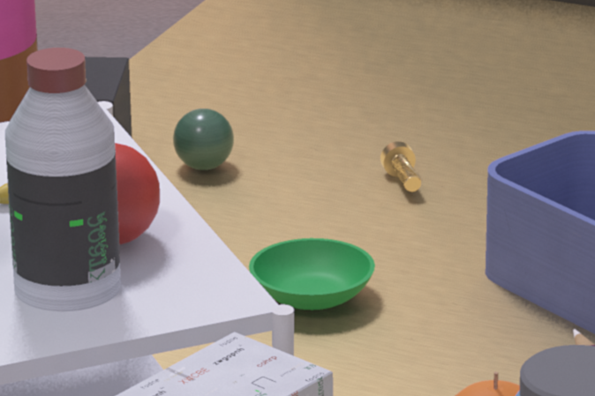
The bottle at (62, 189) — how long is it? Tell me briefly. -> The overall length of the bottle at (62, 189) works out to 0.14 m.
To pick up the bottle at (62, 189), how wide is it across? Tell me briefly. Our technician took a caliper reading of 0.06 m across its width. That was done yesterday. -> The width across the bottle at (62, 189) works out to 0.06 m.
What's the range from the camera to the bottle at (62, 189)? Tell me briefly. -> Measured from the camera, the bottle at (62, 189) is 1.62 m away.
